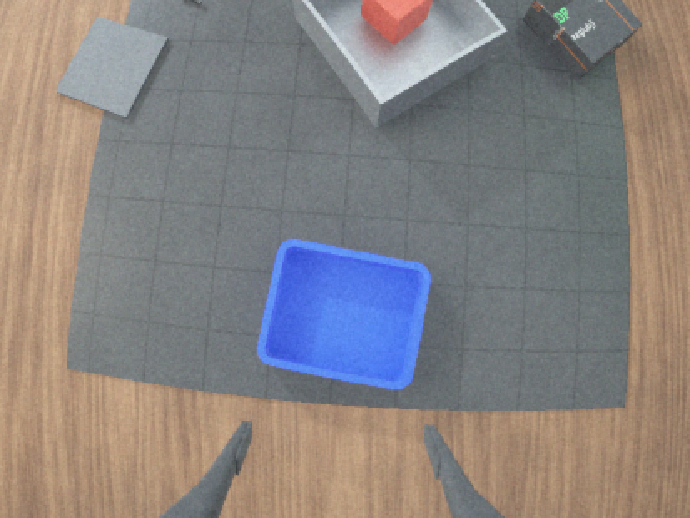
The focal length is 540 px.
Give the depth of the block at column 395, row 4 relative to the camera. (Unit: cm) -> 38 cm
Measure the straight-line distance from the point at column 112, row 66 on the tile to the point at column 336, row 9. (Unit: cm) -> 19.8 cm
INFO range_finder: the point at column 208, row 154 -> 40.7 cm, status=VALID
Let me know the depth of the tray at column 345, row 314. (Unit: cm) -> 39.1 cm
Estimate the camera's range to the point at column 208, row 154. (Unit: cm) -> 40.7 cm
